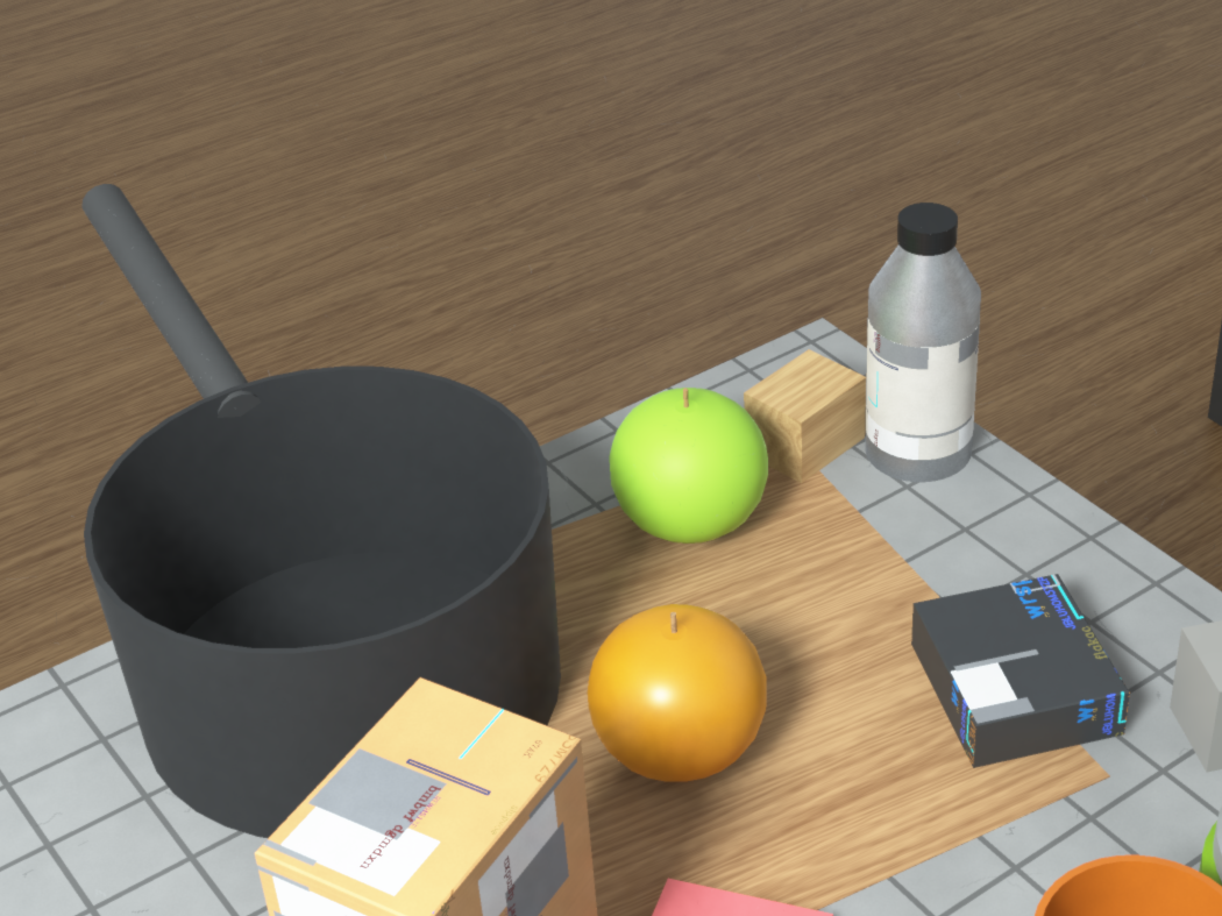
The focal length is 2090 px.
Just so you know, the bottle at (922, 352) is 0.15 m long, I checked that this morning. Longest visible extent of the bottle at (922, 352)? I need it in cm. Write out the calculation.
Actual span = 15.0 cm (as stated)
No estimate is needed, so the answer is 15.0 cm.
